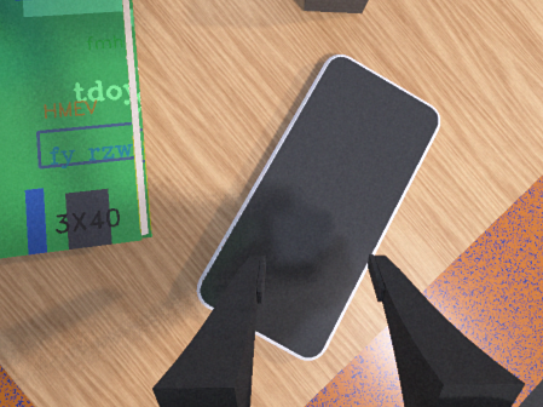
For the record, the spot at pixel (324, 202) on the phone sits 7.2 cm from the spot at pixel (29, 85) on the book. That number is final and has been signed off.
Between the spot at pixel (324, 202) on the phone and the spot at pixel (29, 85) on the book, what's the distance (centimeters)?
7.2cm

